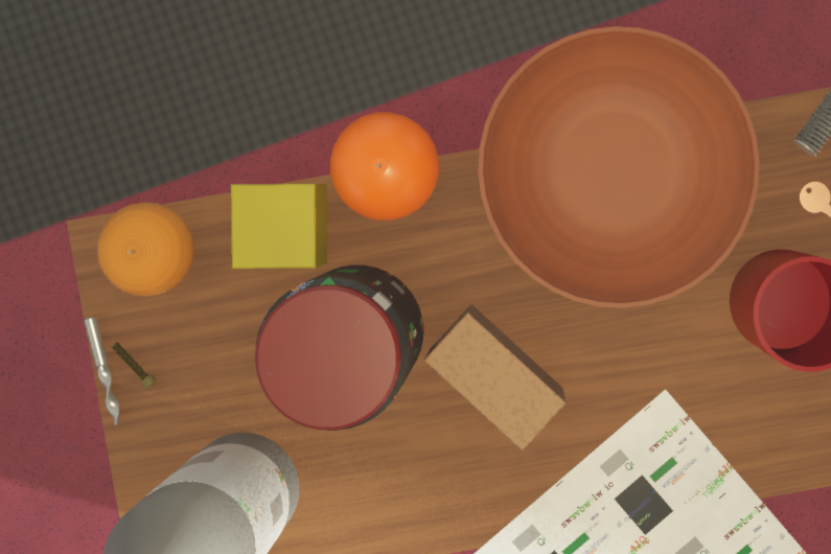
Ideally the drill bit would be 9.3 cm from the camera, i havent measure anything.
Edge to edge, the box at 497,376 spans 4.6 cm.
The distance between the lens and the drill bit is 90.4 cm.
